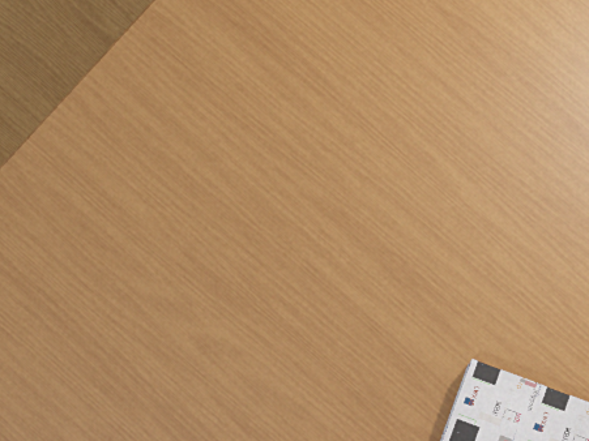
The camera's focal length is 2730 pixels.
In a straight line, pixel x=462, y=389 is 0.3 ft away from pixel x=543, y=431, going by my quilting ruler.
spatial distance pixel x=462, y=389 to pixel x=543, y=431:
0.3 ft
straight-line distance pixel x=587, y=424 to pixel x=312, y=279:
1 ft
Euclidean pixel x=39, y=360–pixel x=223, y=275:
0.7 ft
